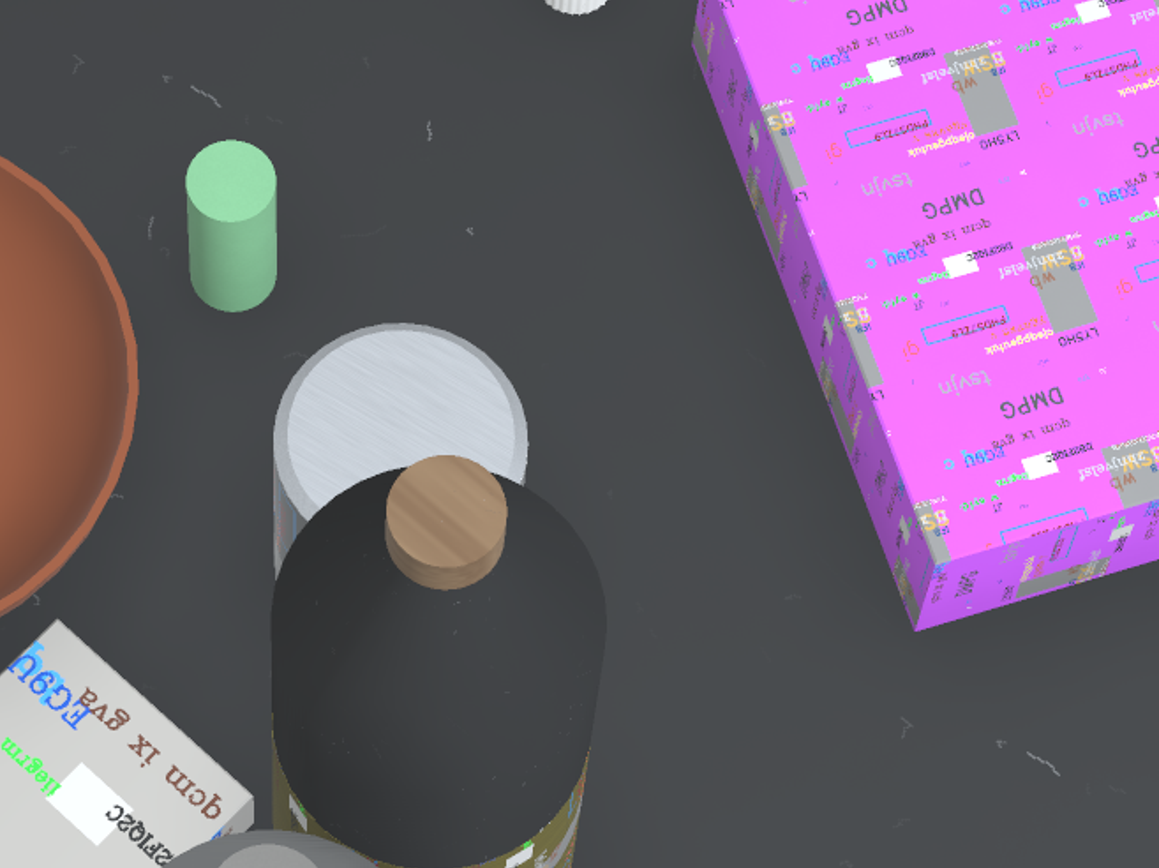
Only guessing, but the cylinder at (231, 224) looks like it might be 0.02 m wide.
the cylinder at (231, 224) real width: 0.03 m
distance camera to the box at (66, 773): 1.61 m
